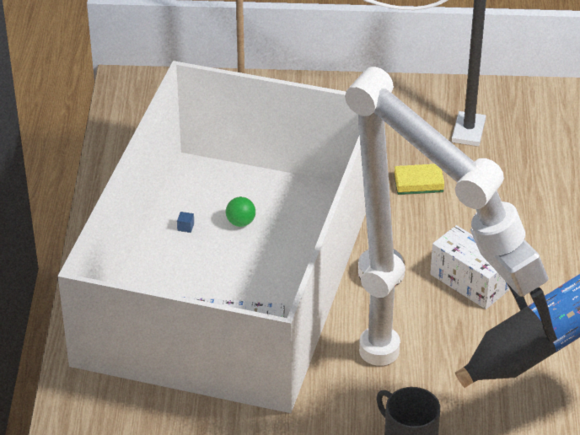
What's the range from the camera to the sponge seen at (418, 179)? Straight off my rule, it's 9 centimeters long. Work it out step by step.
Actual span = 9.0 cm (given)
Opposite edges: (396, 180), (443, 177)
Span in pixels = sqrt((443 - 396)^2 + (180 - 177)^2) = 47 px
Focal length ≈ 1820 px
Depth = focal length * actual span / span in pixels = 1820 * 9.0 / 47 = 348.5 cm
